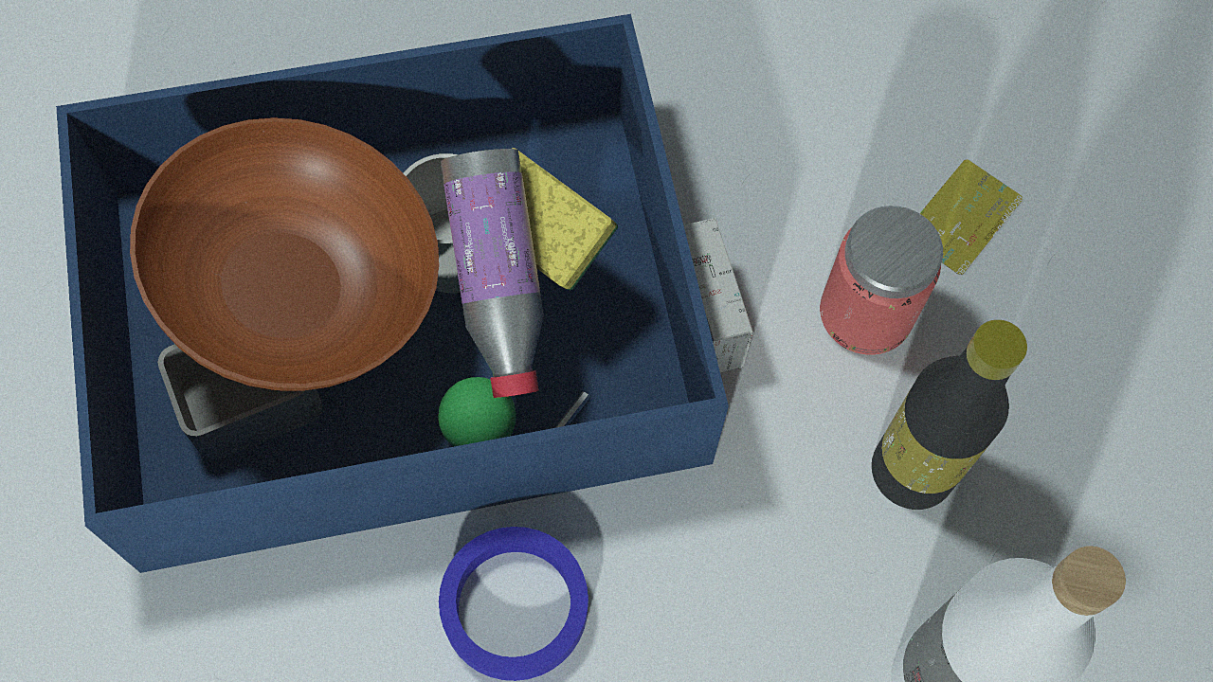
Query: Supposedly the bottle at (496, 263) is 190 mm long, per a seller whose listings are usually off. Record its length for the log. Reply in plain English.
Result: Roughly 156 mm.
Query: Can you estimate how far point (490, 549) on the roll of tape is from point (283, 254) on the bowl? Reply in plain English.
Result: About 246 mm.
